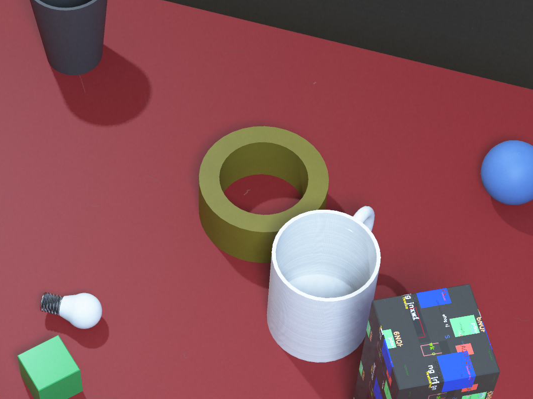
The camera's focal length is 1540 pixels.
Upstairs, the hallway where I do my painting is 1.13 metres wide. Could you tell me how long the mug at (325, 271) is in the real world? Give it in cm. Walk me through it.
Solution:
Depth ~ 124.4 cm
Edges: (317, 362), (329, 210)
Span in pixels = sqrt((329 - 317)**2 + (362 - 210)**2) = 152 px
Actual span = depth * span in pixels / focal length = 124.4 * 152 / 1540 = 12.3 cm
